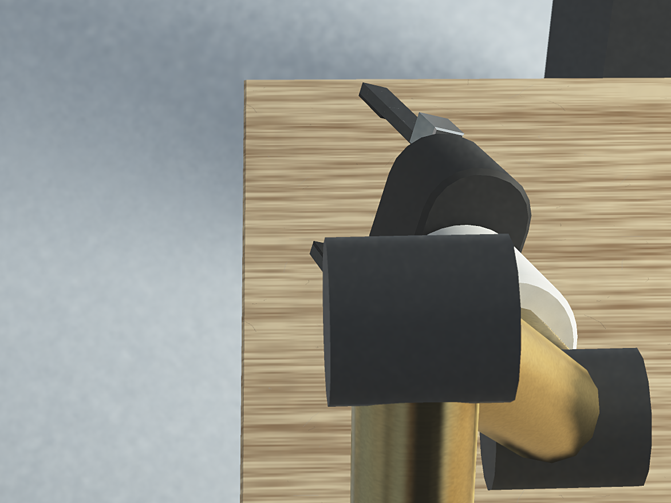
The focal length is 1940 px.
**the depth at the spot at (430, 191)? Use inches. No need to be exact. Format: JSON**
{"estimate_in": 36}

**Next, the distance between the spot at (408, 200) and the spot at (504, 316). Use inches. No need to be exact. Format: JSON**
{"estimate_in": 12}

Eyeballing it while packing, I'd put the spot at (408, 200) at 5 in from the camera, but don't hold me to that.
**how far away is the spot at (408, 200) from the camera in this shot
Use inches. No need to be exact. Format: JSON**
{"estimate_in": 37}

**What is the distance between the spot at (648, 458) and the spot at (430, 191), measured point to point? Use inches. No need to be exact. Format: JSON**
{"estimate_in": 7}

